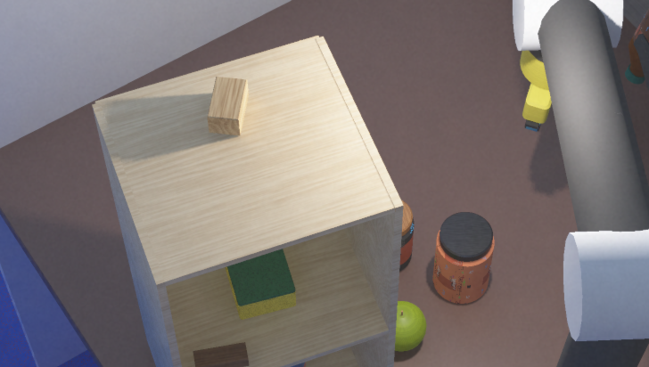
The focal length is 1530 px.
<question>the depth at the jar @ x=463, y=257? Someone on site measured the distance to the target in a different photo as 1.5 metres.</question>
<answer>1.96 metres</answer>
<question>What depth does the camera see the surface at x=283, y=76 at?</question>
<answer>1.61 metres</answer>
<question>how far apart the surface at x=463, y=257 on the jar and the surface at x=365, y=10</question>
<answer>0.54 metres</answer>
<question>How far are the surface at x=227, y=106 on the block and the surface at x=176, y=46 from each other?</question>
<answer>0.74 metres</answer>
